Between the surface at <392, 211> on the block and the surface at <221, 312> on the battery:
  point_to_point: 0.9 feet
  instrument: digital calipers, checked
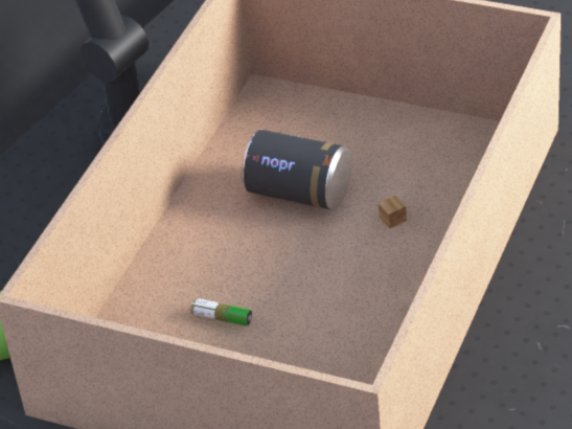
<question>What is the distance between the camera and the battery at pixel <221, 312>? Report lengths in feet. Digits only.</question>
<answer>7.8</answer>
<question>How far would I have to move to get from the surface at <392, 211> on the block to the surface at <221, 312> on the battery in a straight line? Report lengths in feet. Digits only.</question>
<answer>0.9</answer>
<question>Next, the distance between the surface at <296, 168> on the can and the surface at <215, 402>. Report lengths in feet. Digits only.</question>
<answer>1.5</answer>
